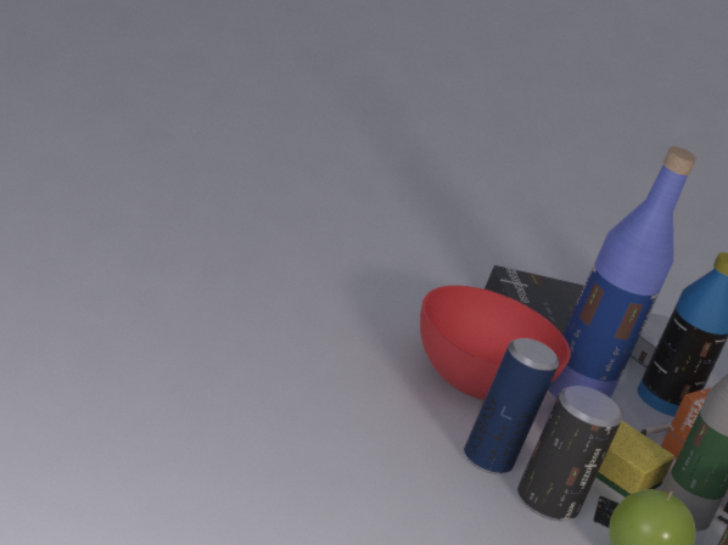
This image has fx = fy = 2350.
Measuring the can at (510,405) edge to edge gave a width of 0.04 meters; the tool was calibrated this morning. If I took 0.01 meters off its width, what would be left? 0.03 meters
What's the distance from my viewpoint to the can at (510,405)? 1.79 meters
